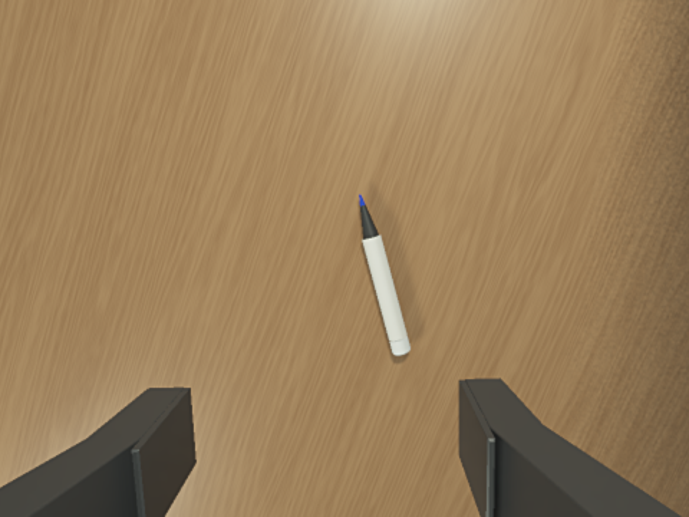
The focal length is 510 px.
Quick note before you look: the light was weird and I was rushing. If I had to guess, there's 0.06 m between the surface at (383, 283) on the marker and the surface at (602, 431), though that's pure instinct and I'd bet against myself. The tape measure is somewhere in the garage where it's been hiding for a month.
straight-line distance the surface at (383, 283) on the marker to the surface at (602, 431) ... 0.17 m.
